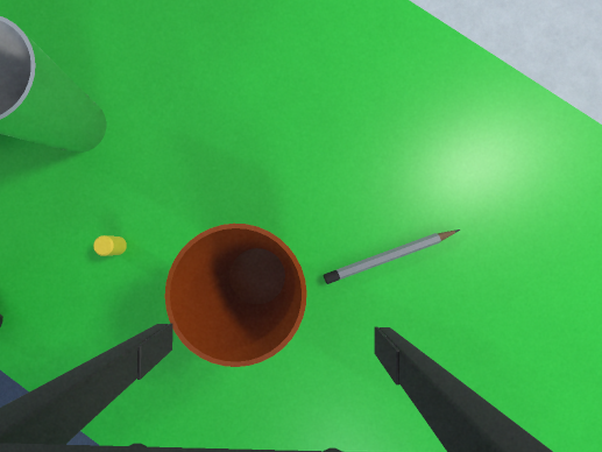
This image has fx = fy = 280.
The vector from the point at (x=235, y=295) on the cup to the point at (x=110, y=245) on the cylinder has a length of 0.12 m.
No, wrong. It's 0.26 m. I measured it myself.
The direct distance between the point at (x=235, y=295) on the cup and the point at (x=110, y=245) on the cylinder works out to 0.26 m.
